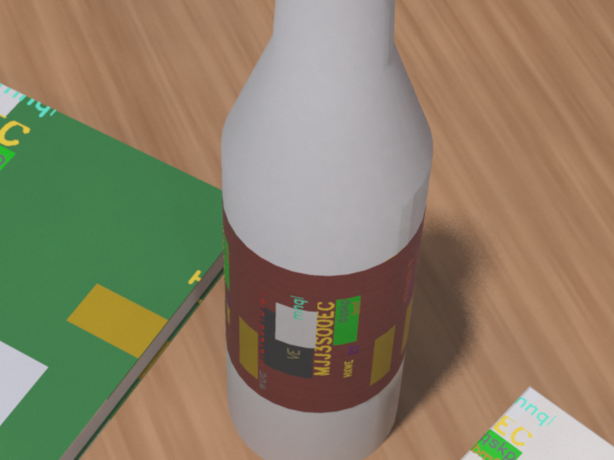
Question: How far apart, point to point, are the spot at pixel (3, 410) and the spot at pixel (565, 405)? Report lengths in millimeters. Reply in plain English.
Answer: Straight-line distance, the spot at pixel (3, 410) to the spot at pixel (565, 405): 195 millimeters.

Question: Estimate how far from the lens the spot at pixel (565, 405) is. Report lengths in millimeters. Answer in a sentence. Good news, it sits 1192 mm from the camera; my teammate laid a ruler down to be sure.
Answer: In camera coordinates, the spot at pixel (565, 405) has a depth of 1192 millimeters.

